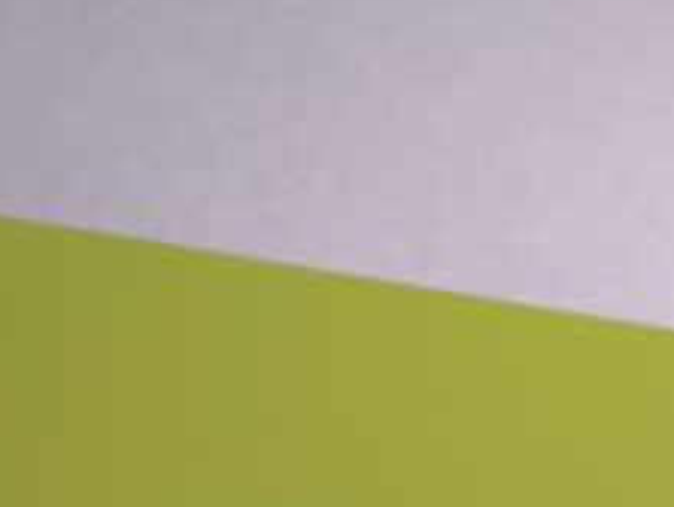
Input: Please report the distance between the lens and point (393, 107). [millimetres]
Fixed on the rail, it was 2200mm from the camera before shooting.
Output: The answer is 2200mm.
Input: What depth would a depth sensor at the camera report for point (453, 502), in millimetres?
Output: The depth is 334mm.
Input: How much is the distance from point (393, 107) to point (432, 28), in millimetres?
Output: Straight line: 447mm.
